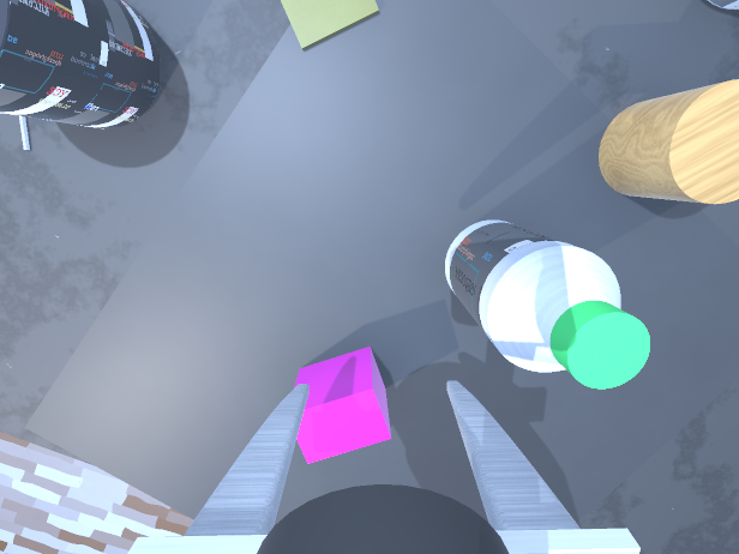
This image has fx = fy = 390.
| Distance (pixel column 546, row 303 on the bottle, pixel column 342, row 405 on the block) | 130 millimeters. |
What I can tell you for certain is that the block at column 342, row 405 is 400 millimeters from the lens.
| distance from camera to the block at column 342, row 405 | 400 millimeters. |
